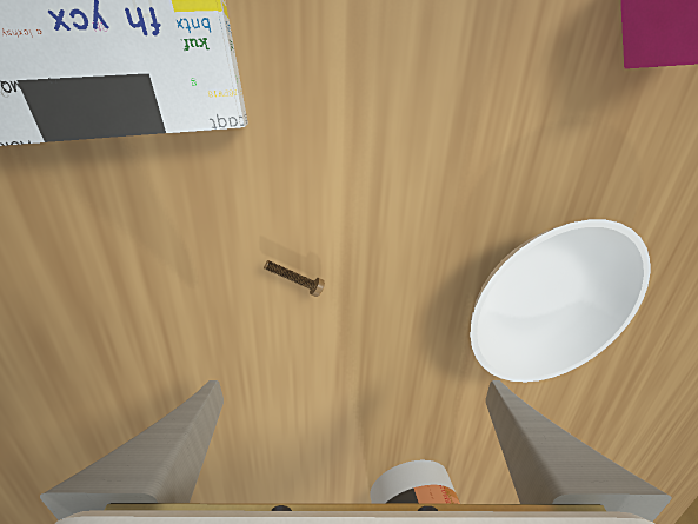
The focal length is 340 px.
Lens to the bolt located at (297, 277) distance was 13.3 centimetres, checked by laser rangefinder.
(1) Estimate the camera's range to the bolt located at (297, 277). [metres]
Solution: 0.133 m
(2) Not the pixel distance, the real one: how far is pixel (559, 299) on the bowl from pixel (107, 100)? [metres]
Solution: 0.193 m
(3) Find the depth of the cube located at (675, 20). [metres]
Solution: 0.099 m
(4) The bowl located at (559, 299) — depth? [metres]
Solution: 0.163 m
